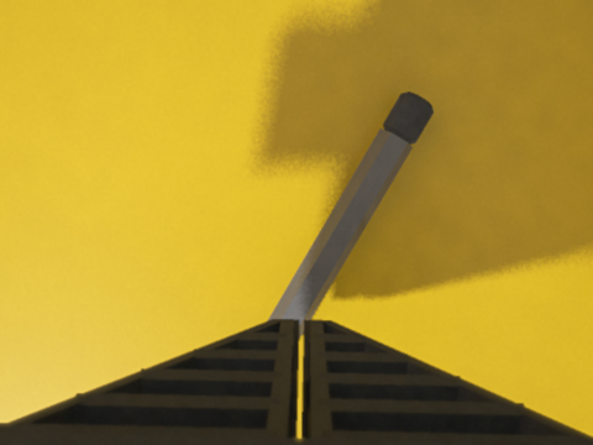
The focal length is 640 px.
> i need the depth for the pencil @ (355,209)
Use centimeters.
12.3
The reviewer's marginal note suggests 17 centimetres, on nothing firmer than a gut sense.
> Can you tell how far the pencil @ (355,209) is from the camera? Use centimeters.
12.3
